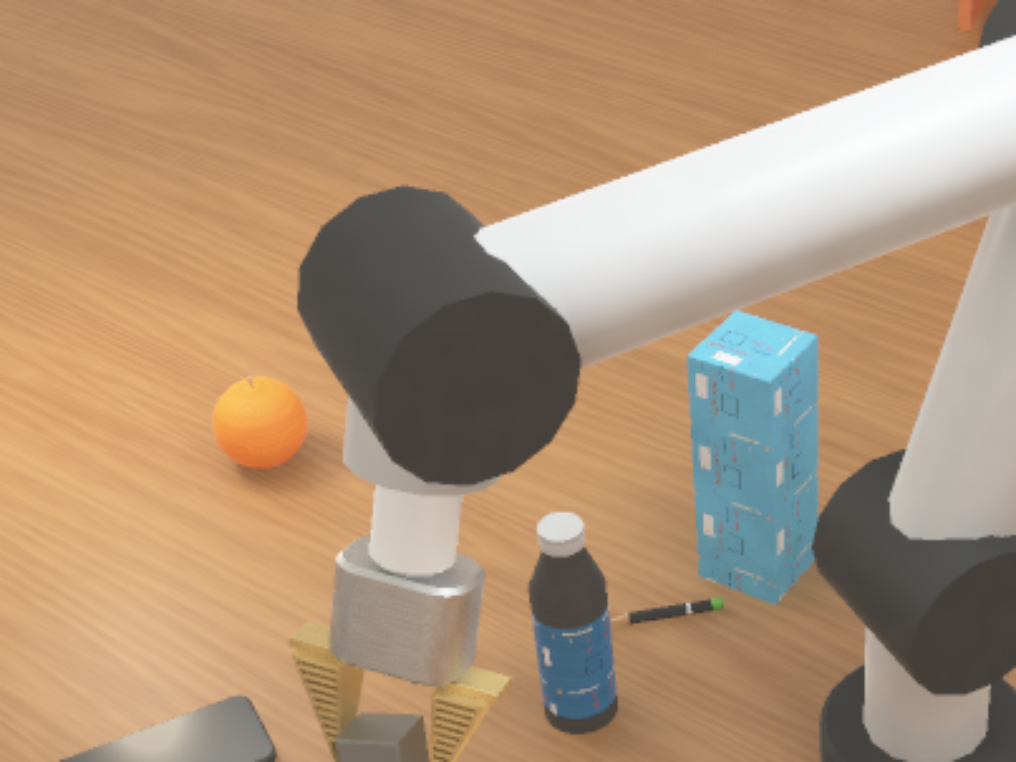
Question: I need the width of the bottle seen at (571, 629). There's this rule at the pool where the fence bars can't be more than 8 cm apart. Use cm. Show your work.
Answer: Depth ~ 126.6 cm
Edges: (532, 627), (607, 619)
Size in the image = sqrt((607 - 532)**2 + (627 - 619)**2) = 75 px
Focal length ~ 1920 px
Real size = depth * size in the image / focal length = 126.6 * 75 / 1920 = 4.9 cm
